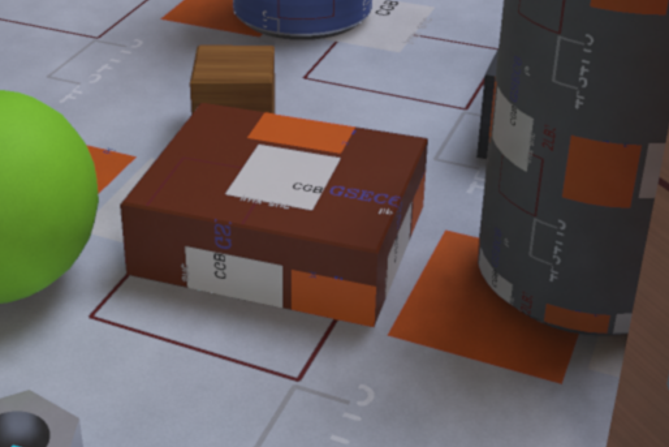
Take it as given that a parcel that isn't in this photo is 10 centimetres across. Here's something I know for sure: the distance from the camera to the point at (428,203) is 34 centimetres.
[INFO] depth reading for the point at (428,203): 34 centimetres
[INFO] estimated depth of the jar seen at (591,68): 24.9 centimetres
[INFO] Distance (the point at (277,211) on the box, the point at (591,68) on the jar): 8.6 centimetres
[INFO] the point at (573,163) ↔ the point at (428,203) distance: 8.1 centimetres
